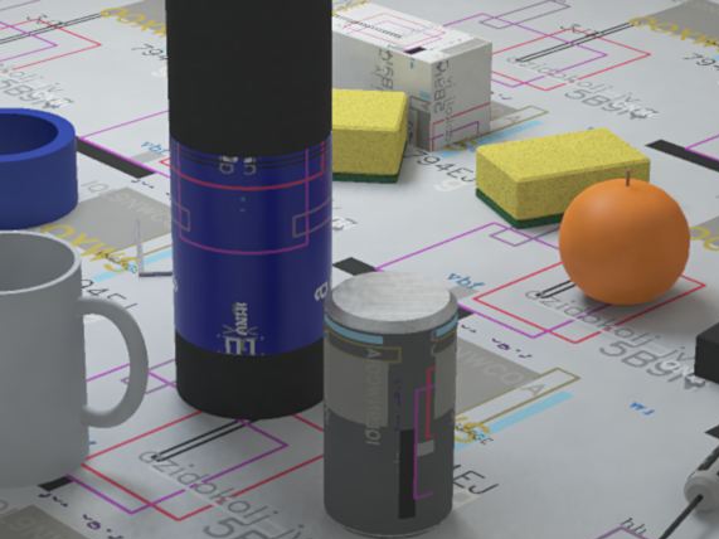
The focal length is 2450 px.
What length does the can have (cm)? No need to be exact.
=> The span of the can along its longest direction is 13 cm.
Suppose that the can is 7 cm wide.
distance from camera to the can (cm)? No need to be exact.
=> The can is at a depth of 129 cm.
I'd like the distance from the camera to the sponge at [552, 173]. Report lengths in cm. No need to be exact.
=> The scene depth at the sponge at [552, 173] is 170 cm.
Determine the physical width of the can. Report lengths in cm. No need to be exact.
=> The can has a width of 7 cm.
